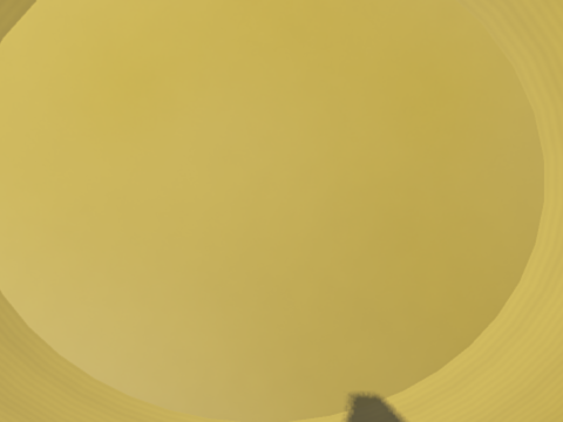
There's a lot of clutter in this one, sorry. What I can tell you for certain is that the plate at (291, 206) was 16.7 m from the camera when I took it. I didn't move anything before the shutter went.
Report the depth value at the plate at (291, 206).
I think there's been a mix-up: it looks like 16.7cm, not 16.7 m.
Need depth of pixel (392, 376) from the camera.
approx. 19.9cm
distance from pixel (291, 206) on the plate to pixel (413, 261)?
approx. 3.8cm
